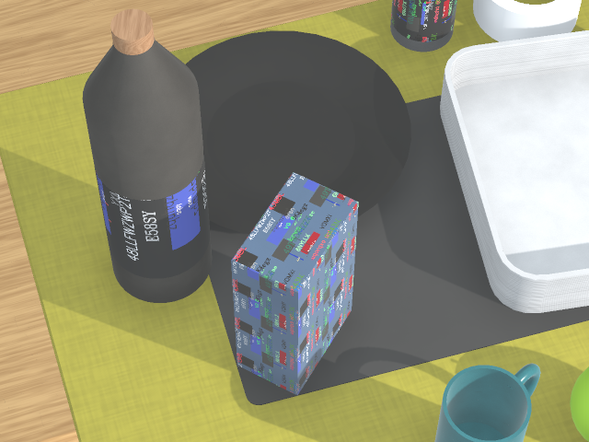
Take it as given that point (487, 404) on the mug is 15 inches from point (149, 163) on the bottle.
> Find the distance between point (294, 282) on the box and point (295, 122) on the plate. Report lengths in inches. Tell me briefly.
14.4 inches
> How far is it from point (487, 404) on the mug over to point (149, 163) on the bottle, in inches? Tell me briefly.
Straight line: 15 inches.
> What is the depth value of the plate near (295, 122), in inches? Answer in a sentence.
It's 63.1 inches away.
